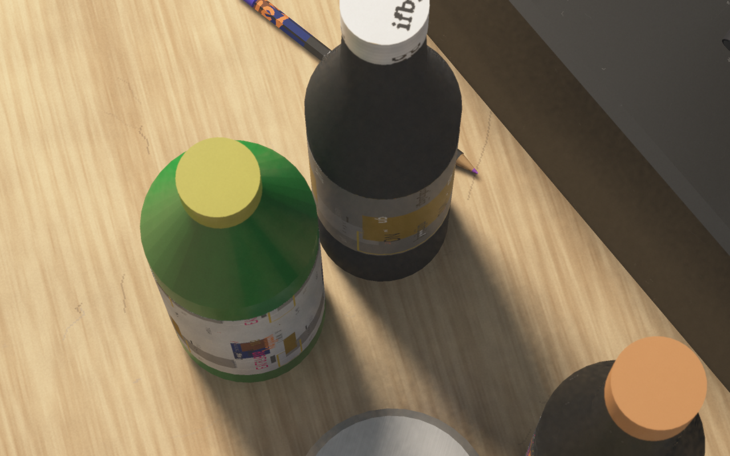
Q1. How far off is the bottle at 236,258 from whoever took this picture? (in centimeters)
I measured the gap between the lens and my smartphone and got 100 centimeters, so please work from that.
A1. ~69.3 centimeters

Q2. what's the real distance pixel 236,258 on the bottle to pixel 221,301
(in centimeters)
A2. ~2.3 centimeters

